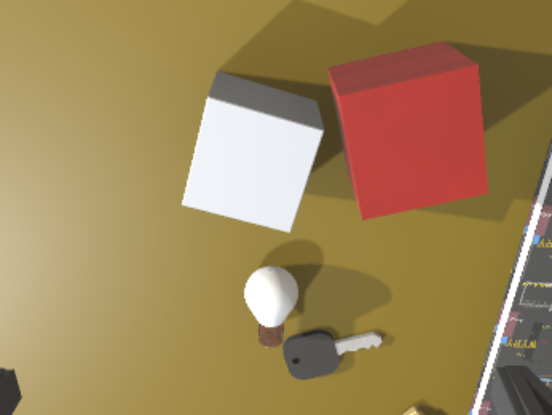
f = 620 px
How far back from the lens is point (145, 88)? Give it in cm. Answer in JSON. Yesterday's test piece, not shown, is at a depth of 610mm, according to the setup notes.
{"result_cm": 25.3}
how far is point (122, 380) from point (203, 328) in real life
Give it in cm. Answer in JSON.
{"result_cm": 5.3}
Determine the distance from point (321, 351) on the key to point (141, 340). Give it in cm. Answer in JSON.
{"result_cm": 8.8}
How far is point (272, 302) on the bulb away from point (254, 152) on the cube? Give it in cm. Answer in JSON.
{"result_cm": 7.6}
